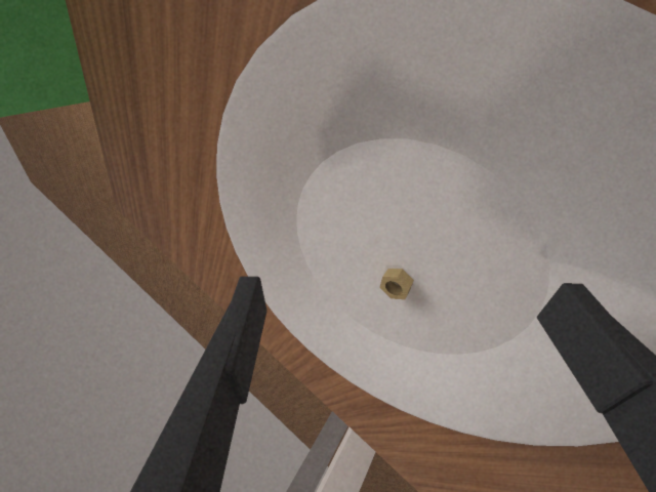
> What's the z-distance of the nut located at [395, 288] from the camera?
about 17 cm
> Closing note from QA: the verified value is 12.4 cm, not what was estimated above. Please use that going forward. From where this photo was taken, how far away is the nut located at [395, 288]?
12.4 cm
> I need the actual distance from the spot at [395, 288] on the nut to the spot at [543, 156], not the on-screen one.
about 7.1 cm
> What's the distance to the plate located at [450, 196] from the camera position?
about 9.2 cm
